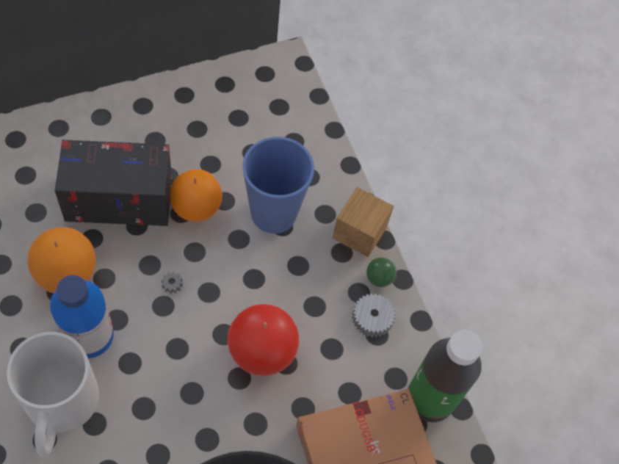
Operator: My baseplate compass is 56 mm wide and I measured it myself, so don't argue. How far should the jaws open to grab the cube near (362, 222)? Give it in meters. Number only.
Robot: 0.052
